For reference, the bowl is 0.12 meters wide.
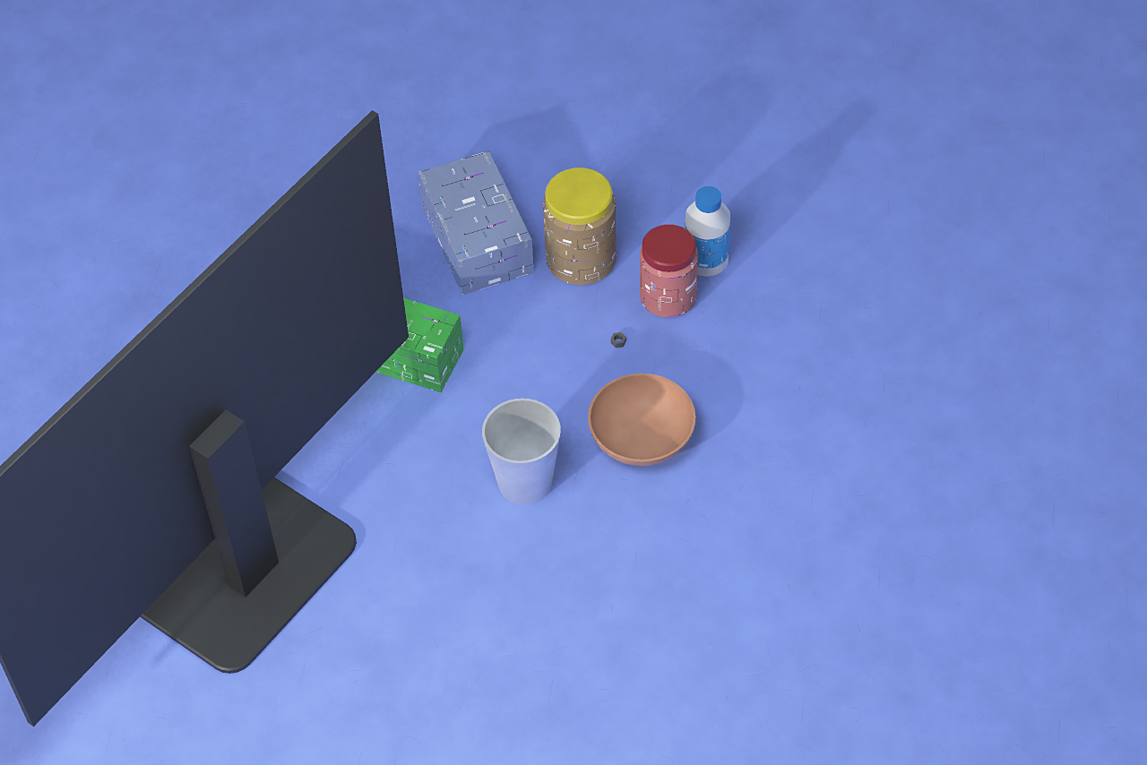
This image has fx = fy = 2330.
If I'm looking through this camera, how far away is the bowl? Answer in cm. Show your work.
True size ≈ 12.0 cm, as given
Edges: (588, 419), (694, 419)
Size in pixels = 694 − 588 = 106 px
Depth = focal length × true size / size in pixels = 2330 × 12.0 / 106 = 263.8 cm
